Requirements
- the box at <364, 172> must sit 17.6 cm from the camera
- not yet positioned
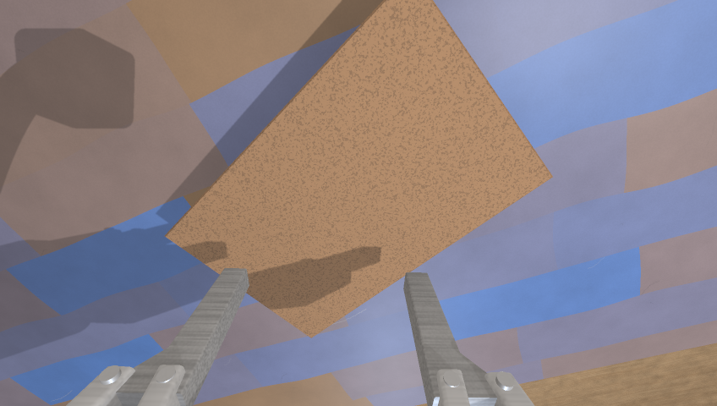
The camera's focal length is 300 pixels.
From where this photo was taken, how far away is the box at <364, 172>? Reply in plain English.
The camera sees the box at <364, 172> at a depth of 13.8 cm.

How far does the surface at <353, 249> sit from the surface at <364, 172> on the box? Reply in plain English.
The 3D distance between the surface at <364, 172> on the box and the surface at <353, 249> comes to 4.4 cm.

